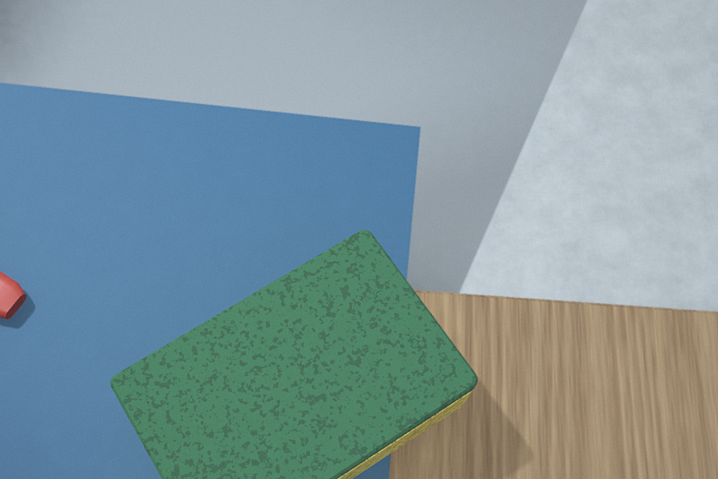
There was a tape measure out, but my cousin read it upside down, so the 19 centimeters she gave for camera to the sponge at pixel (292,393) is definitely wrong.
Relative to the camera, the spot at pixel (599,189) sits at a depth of 142 centimeters.
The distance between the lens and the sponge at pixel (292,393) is 30 centimeters.
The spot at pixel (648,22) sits 157 centimeters from the camera.
